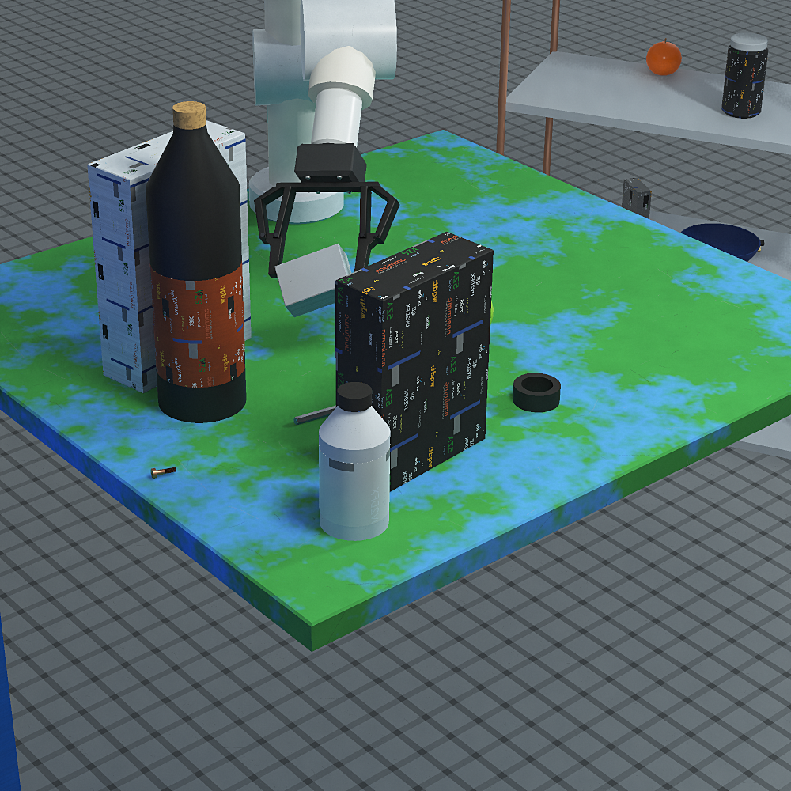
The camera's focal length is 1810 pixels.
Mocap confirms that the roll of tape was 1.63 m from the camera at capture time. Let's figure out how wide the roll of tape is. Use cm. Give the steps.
Distance: about 163.0 cm (as stated)
Edge pixels: (513, 392), (559, 392)
Size in pixels = 559 - 513 = 46 px
Actual size = distance * size in pixels / focal length = 163.0 * 46 / 1810 = 4.1 cm
